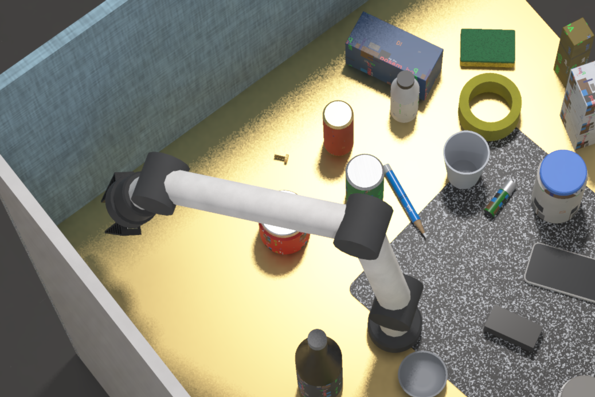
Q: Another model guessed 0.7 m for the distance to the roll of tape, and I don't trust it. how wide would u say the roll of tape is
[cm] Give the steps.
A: Depth: about 356.3 cm
Opposite edges: (459, 100), (520, 112)
Span in pixels = sqrt((520 - 459)^2 + (112 - 100)^2) = 62 px
Focal length: about 2060 px
Physical span = depth * span in pixels / focal length = 356.3 * 62 / 2060 = 10.7 cm
